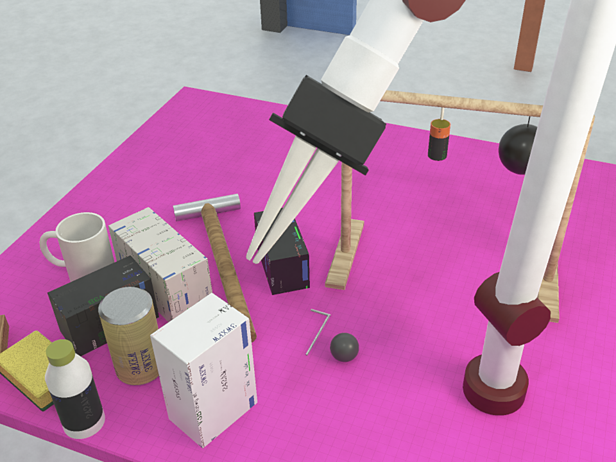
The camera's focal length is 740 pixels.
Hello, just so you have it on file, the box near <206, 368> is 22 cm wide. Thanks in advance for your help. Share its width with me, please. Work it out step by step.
Actual span = 22.0 cm (as stated)
Answer: 22.0 cm
